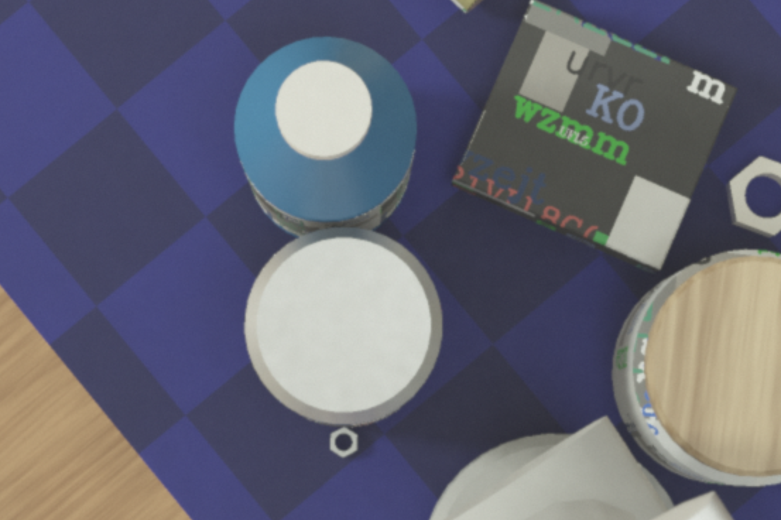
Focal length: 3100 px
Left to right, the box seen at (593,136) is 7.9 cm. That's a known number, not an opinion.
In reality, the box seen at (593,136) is 7.9 cm wide.
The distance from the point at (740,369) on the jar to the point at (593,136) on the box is 12.4 cm.
